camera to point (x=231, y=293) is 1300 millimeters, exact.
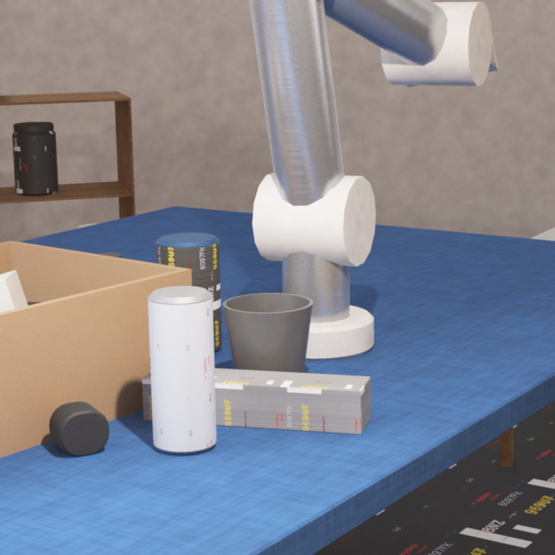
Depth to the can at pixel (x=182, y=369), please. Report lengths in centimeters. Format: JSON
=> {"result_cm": 84.4}
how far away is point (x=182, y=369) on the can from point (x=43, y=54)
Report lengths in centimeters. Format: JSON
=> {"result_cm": 235}
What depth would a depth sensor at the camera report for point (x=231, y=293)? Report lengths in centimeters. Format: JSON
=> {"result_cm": 130}
